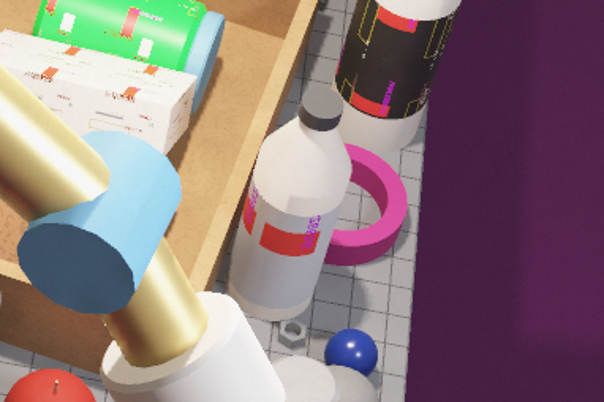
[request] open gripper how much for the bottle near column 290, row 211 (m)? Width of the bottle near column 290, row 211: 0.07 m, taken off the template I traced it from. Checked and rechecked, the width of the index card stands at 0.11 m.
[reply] 0.07 m
